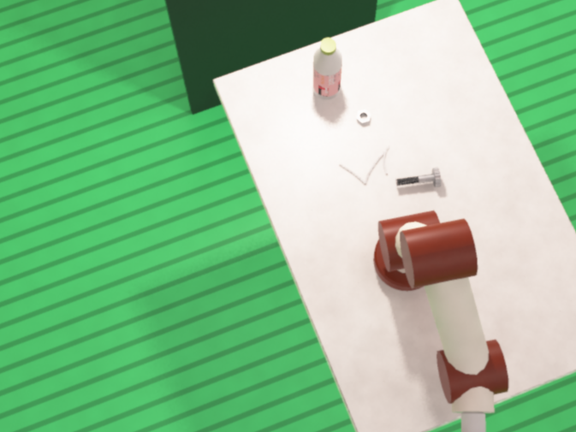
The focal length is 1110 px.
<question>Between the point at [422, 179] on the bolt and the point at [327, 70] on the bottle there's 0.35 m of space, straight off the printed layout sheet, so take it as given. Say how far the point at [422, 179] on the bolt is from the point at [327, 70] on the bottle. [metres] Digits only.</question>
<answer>0.35</answer>
